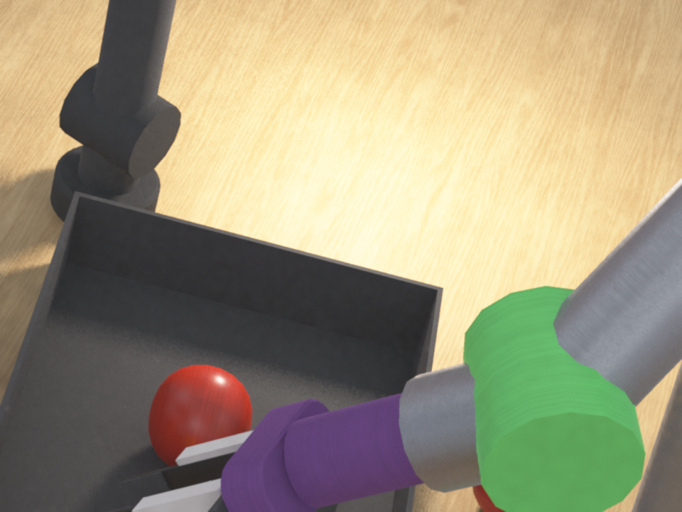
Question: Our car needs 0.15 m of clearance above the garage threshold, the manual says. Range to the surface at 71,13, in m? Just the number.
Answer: 2.06

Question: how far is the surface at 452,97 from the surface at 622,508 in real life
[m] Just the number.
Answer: 0.5

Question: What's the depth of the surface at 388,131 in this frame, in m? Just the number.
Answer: 2.04

